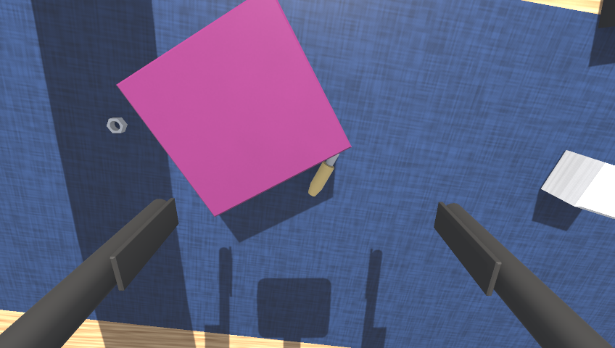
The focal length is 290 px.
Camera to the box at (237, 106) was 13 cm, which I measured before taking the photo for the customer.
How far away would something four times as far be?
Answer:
That comes to 52 cm.
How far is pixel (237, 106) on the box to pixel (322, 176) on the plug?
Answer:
The vector from pixel (237, 106) on the box to pixel (322, 176) on the plug has a length of 8.6 cm.
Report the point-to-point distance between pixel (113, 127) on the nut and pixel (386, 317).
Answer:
The 3D distance between pixel (113, 127) on the nut and pixel (386, 317) comes to 26.2 cm.
